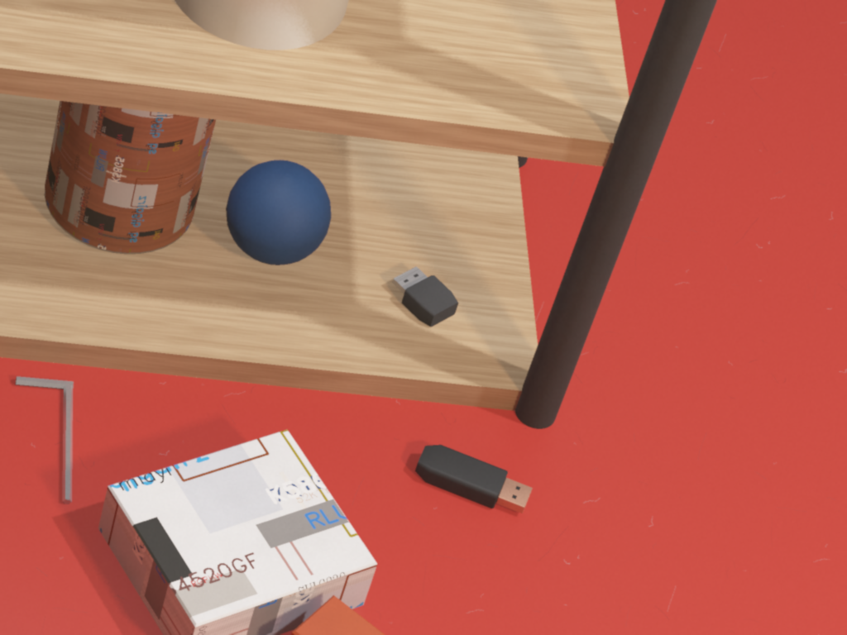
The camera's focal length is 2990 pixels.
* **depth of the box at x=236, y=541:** 117.9 cm
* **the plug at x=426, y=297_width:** 1.9 cm
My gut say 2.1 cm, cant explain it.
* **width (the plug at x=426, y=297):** 1.9 cm
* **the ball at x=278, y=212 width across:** 4.4 cm
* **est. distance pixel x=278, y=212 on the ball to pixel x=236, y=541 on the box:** 16.4 cm
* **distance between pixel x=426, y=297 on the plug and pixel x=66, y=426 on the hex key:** 17.1 cm
